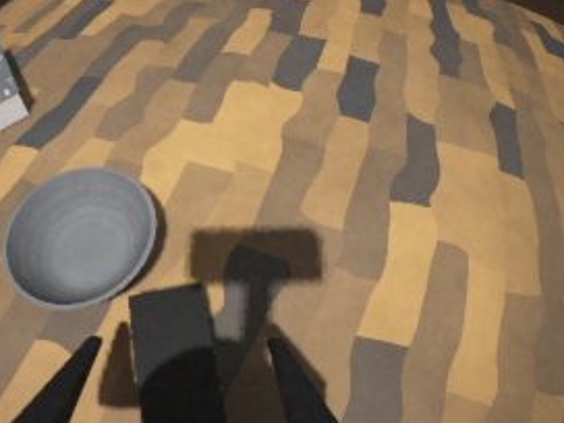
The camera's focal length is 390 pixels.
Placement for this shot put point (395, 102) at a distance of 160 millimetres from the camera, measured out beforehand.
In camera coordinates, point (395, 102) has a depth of 160 millimetres.
